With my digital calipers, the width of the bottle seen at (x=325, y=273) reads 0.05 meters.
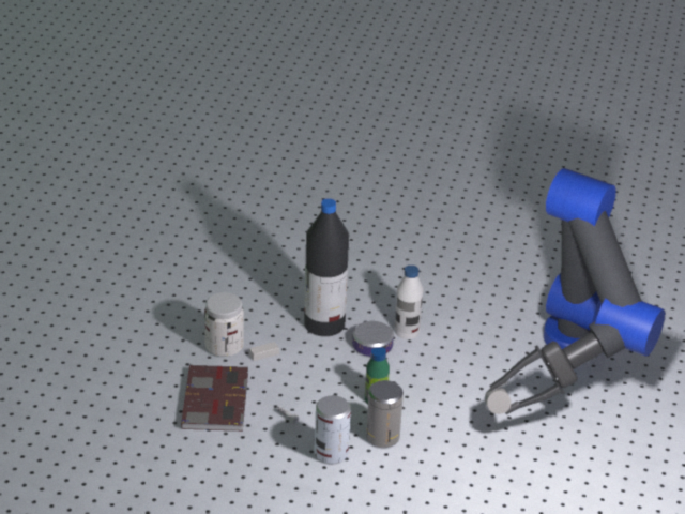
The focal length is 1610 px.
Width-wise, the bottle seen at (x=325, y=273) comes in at 0.05 meters.
